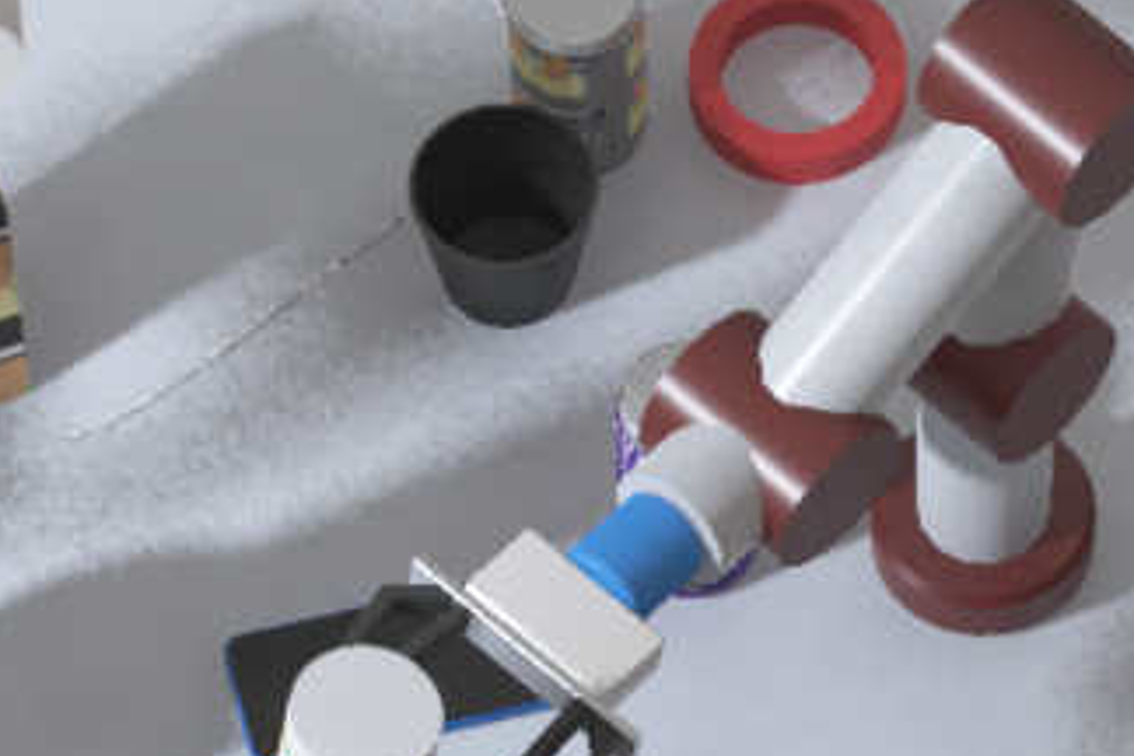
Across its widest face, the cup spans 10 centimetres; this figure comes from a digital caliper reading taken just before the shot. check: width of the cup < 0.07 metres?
no
